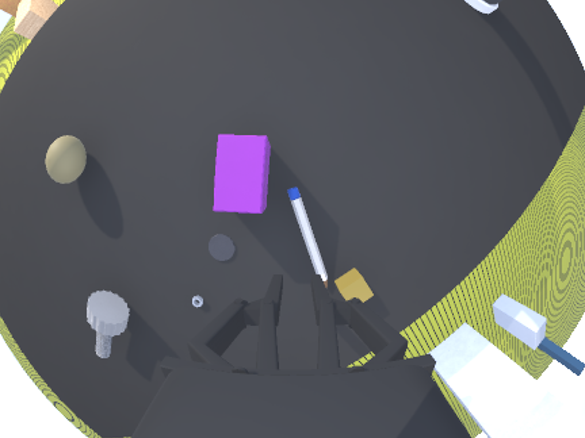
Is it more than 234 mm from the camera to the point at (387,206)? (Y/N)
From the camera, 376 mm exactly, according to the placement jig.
Y.

